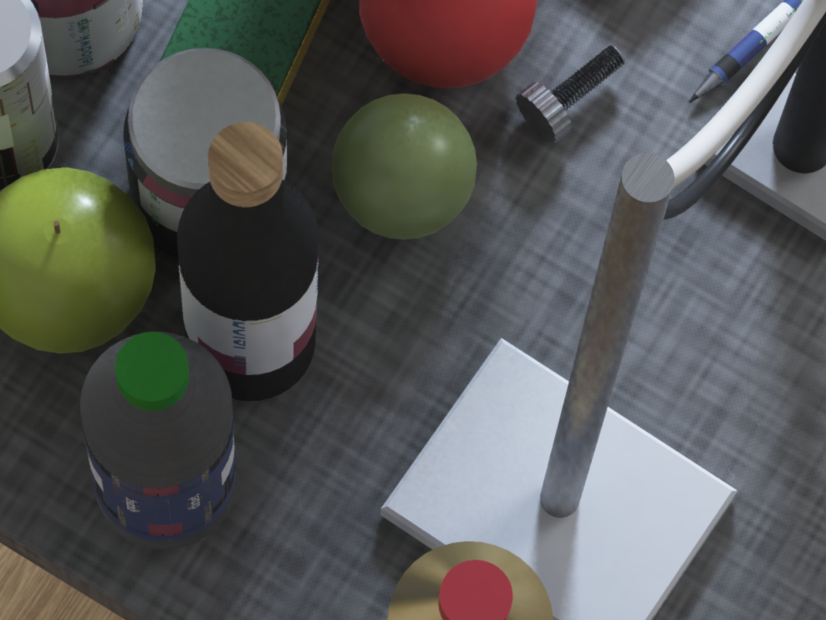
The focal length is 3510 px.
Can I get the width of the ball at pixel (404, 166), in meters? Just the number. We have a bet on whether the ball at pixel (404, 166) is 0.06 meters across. 0.07
